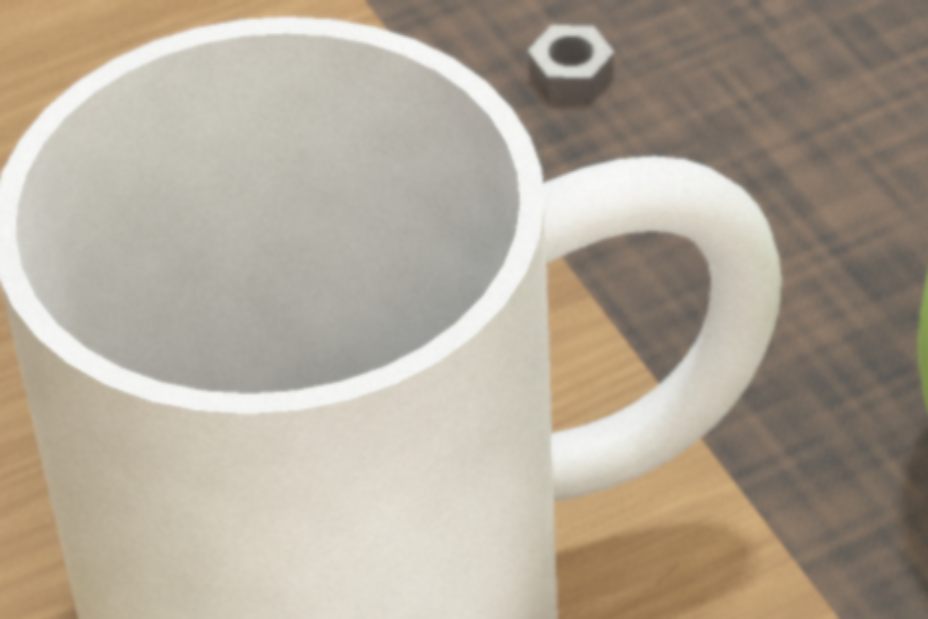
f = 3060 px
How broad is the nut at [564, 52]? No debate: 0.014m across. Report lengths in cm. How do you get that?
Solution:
Real size ≈ 1.4 cm (given)
Answer: 1.4 cm
